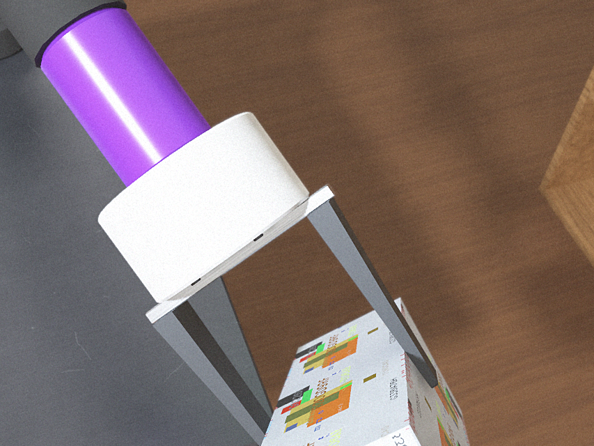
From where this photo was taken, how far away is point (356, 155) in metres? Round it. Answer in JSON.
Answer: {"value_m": 1.6}
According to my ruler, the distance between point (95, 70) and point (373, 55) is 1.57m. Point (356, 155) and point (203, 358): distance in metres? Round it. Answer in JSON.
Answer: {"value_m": 1.29}
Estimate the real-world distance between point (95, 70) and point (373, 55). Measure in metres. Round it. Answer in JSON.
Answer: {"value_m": 1.57}
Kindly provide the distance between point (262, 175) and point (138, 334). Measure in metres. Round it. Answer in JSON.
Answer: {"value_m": 0.24}
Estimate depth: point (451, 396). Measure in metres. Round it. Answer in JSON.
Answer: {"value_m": 0.42}
